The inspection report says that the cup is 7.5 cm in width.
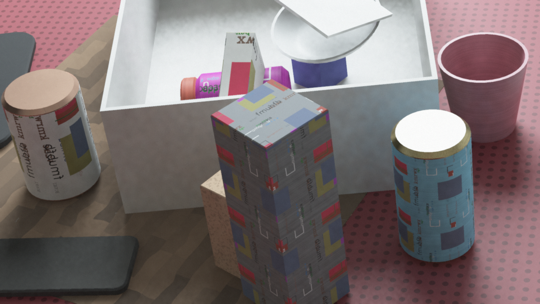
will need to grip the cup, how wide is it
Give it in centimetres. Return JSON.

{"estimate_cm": 7.5}

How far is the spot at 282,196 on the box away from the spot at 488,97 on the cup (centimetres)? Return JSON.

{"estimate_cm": 29.5}

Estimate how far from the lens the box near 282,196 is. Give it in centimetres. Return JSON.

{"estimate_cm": 101.1}

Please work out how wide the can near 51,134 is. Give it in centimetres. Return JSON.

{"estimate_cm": 7.2}

